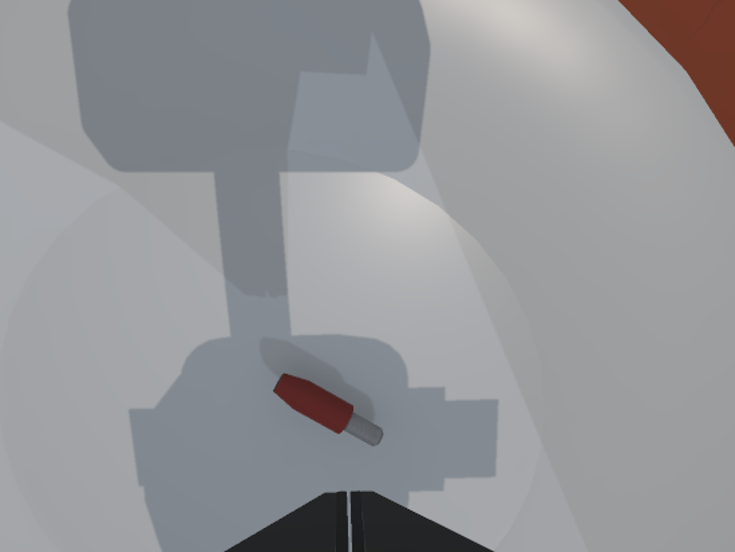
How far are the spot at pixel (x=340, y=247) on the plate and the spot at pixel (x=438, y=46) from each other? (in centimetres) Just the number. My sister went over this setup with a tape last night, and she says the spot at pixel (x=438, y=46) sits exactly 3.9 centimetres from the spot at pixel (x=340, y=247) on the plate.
3.9
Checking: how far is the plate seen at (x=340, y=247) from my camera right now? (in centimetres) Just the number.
10.8
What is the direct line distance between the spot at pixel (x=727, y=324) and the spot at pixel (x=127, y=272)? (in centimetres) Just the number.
11.2
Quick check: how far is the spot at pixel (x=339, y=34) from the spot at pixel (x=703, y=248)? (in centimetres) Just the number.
7.3
